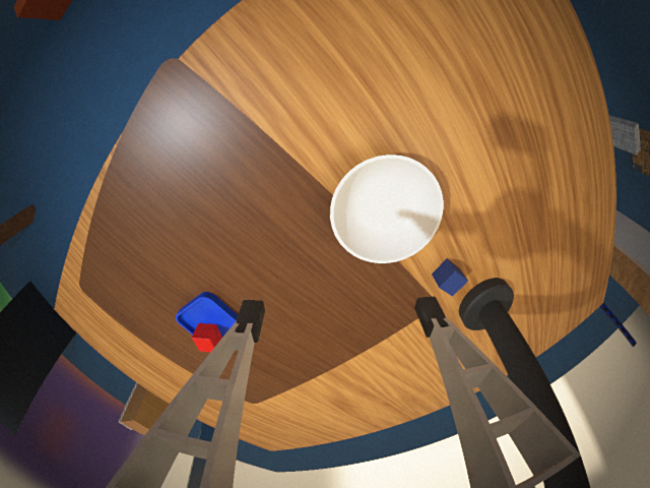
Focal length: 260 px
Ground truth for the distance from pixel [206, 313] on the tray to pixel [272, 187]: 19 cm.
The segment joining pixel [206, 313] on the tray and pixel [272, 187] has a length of 19 cm.
